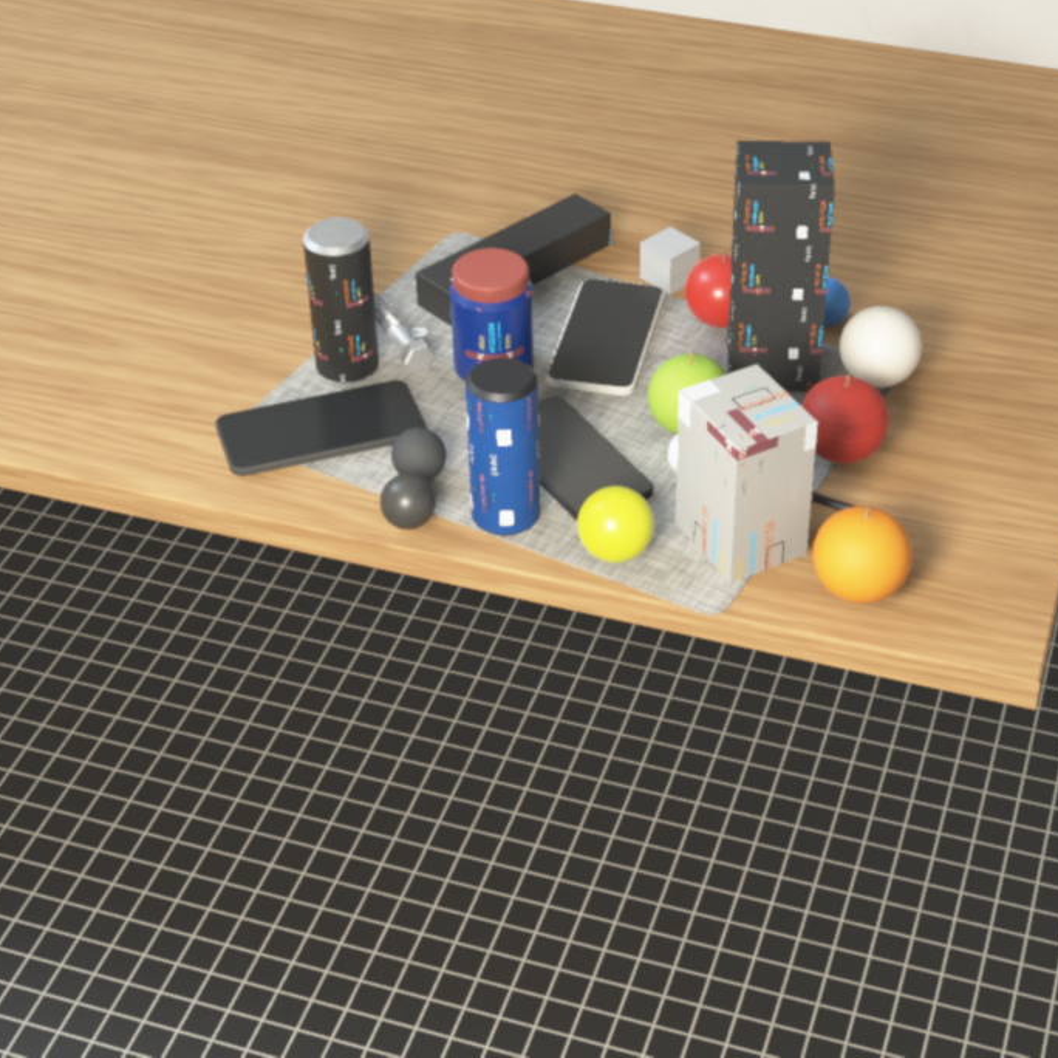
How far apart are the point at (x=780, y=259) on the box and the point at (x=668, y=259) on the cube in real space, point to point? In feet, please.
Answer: 0.6
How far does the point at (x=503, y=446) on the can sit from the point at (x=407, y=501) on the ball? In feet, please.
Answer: 0.3
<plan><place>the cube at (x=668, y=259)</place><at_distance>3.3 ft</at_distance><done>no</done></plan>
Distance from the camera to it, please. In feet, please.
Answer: 6.1
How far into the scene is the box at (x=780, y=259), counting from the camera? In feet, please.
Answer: 5.5
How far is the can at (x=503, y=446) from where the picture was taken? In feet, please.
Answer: 5.1
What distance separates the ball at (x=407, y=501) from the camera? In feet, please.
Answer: 5.3
